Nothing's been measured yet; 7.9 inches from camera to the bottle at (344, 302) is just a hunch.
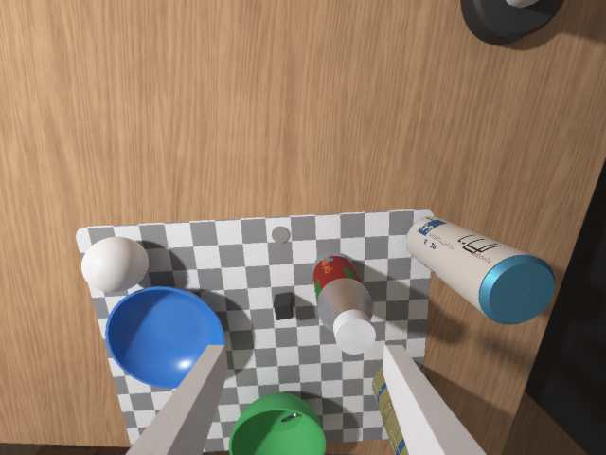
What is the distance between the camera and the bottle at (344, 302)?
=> Approximately 8.5 inches.
